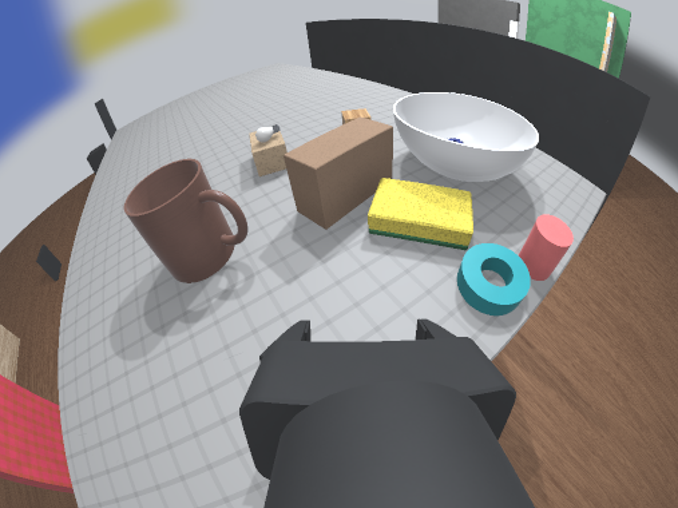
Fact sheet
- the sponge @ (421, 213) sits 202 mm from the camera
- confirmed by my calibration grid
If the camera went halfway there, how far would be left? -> 101 mm
